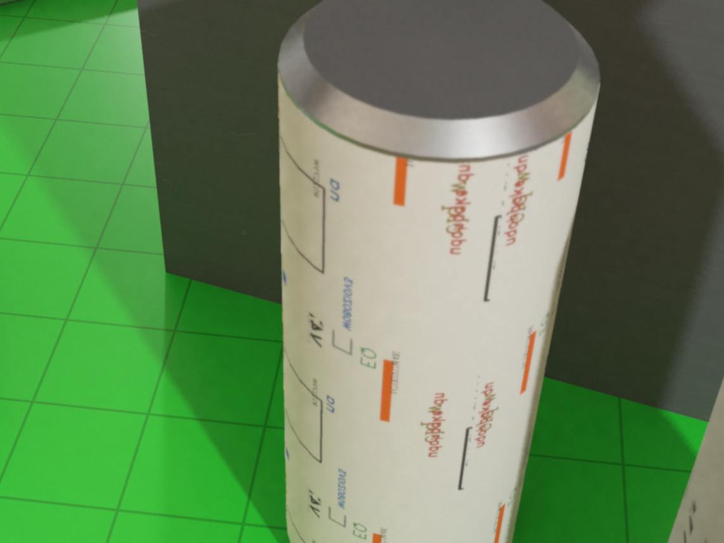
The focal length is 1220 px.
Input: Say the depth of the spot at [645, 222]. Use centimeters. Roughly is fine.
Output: 28 cm
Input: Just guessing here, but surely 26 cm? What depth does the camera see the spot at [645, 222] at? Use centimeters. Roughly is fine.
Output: 28 cm
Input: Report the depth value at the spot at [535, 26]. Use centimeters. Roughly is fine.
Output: 20 cm
